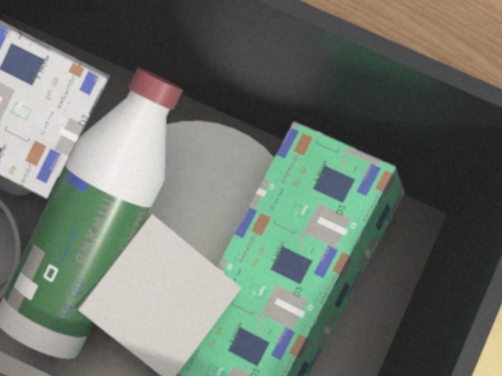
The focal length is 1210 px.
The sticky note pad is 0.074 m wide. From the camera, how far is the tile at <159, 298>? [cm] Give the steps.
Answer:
Actual size: about 7.3 cm
Edge pixels: (113, 262), (206, 333)
Size in the image = sqrt((206 - 113)^2 + (333 - 262)^2) = 117 px
Distance = focal length * actual size / size in the image = 1210 * 7.3 / 117 = 75.5 cm
